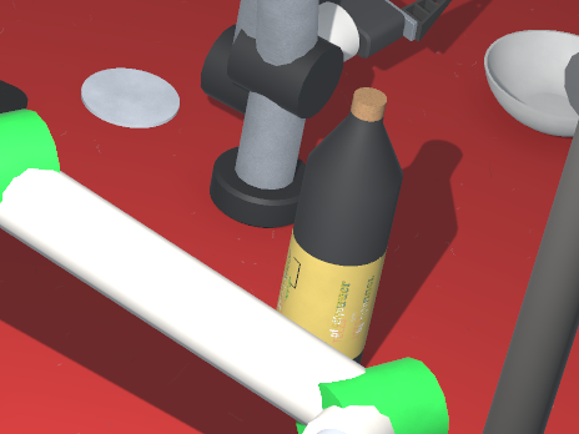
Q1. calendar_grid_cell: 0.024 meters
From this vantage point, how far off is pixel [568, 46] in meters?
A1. Approximately 3.43 meters.

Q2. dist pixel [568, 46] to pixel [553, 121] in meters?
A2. Approximately 0.16 meters.

